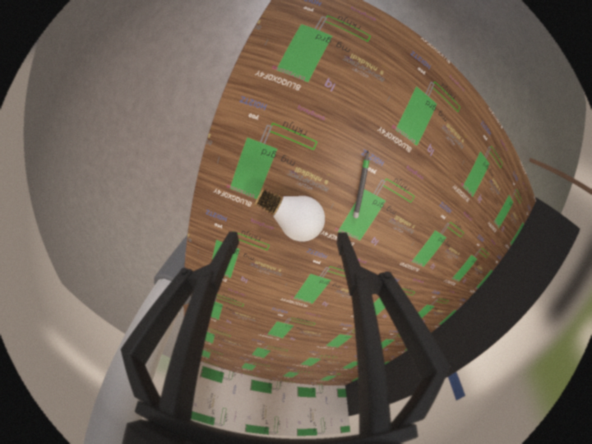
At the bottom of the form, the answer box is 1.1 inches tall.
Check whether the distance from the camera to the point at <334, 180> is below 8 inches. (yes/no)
No
